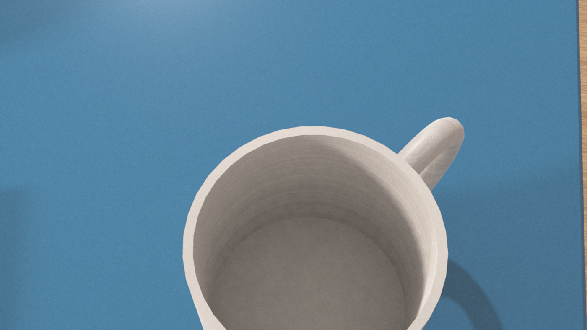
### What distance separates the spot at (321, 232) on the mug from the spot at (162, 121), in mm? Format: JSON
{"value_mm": 82}

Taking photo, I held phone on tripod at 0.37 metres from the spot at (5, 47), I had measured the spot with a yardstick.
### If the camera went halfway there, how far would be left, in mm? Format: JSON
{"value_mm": 185}

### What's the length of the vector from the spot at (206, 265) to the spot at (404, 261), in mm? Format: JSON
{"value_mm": 71}

